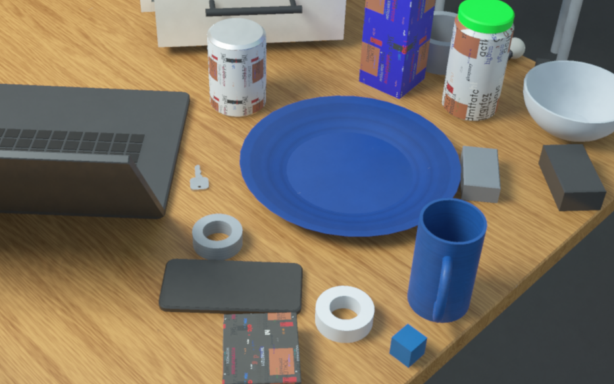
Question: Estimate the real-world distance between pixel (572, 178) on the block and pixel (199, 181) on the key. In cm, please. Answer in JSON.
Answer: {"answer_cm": 44.3}

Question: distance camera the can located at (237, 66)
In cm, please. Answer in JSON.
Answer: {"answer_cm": 109.6}

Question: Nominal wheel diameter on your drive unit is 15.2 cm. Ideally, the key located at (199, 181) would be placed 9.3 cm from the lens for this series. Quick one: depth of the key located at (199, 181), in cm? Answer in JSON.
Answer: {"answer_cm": 104.9}

